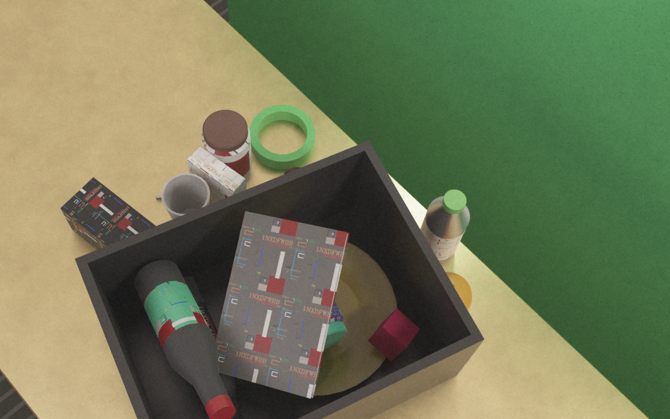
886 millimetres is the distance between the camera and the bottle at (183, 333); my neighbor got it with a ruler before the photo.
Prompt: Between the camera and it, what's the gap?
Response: 886 millimetres.

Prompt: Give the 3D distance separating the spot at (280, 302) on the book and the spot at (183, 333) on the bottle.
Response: 108 millimetres.

